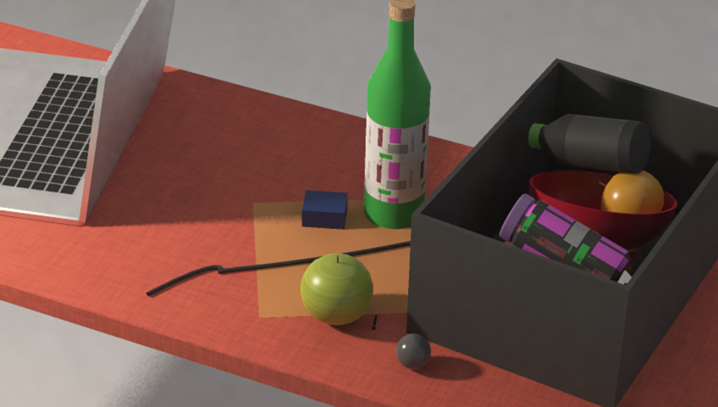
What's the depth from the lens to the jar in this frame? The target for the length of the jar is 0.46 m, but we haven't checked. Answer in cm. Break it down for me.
Real size ≈ 13.8 cm
Opposite edges: (508, 213), (623, 271)
Size in pixels = √((623 - 508)² + (271 - 213)²) = 129 px
Focal length ≈ 1970 px
Depth = focal length · real size / size in pixels = 1970 · 13.8 / 129 = 210.7 cm
